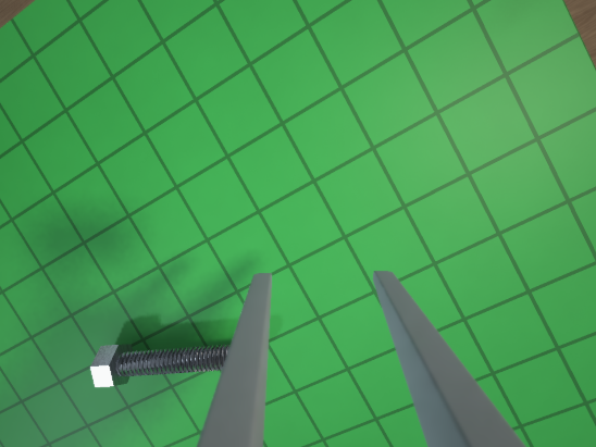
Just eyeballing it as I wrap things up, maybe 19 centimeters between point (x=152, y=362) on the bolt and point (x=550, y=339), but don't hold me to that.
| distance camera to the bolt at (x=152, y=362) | 21 centimeters |
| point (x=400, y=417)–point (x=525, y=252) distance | 13 centimeters |
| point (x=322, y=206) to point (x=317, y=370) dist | 11 centimeters |
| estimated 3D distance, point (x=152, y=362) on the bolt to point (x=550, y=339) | 25 centimeters |
